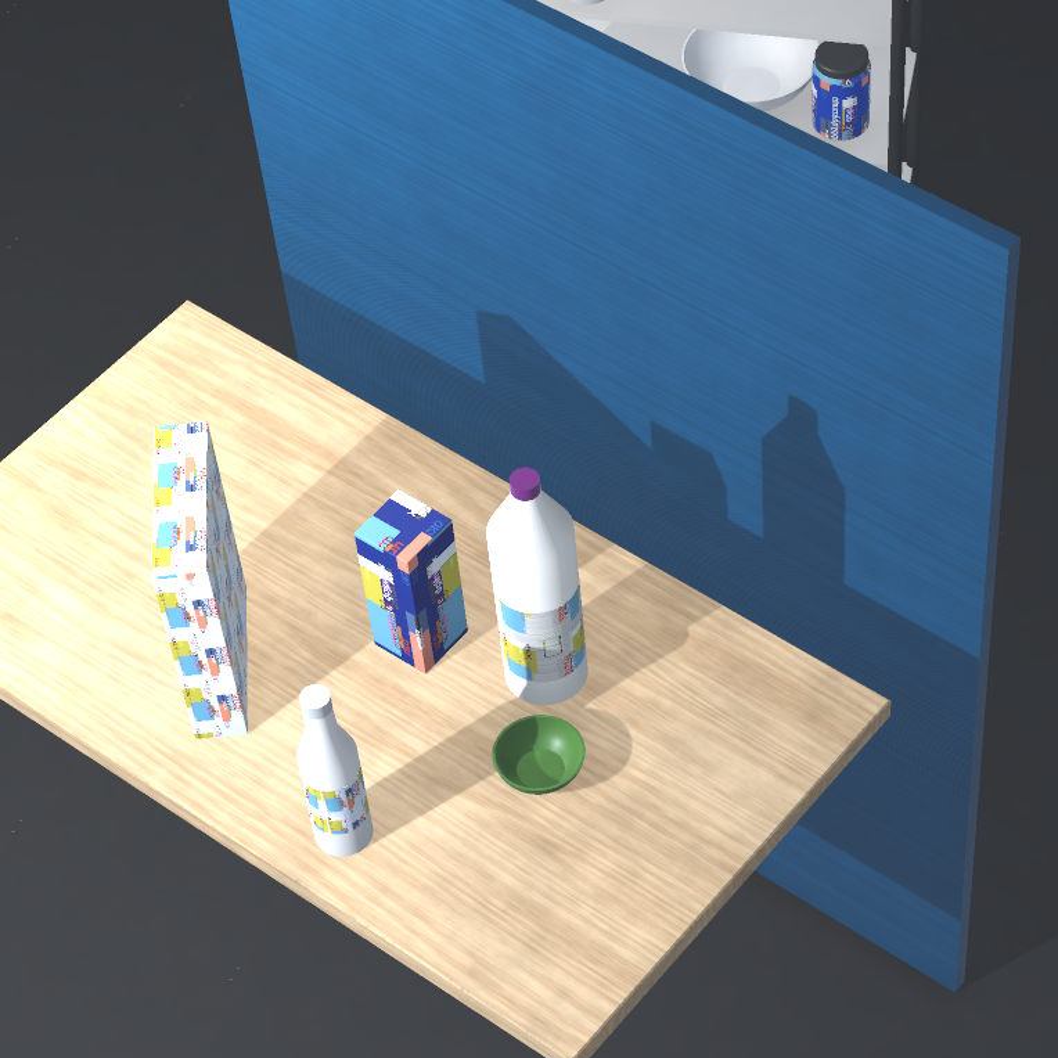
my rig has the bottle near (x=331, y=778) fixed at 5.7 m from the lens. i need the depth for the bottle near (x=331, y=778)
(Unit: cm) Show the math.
Depth = 570.0 cm (as stated)
So the depth is 570.0 cm.
